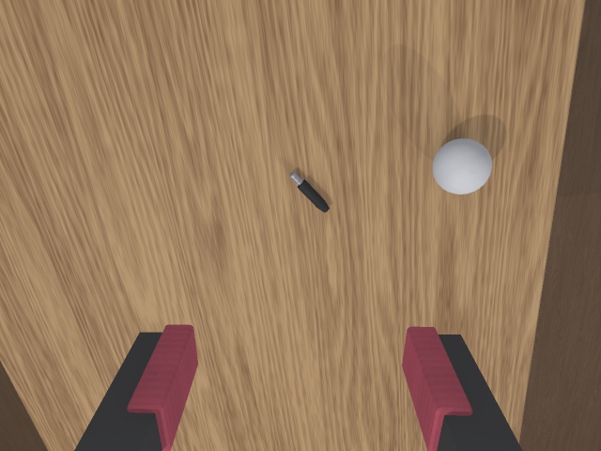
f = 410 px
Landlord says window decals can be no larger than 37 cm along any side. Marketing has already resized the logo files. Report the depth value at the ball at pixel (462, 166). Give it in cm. 27.7
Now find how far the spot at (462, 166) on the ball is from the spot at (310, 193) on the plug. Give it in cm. 11.1
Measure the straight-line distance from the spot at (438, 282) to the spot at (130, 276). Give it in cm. 27.1
